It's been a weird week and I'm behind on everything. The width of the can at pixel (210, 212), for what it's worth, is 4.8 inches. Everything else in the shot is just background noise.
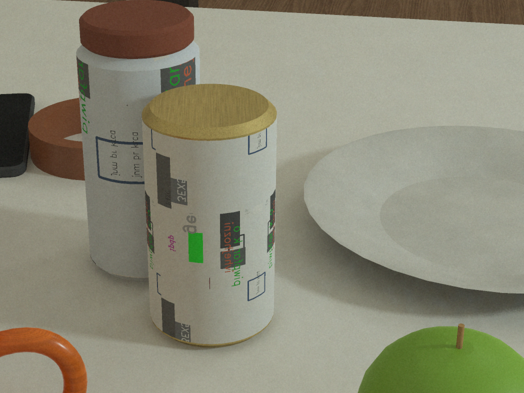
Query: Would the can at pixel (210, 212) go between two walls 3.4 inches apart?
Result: no
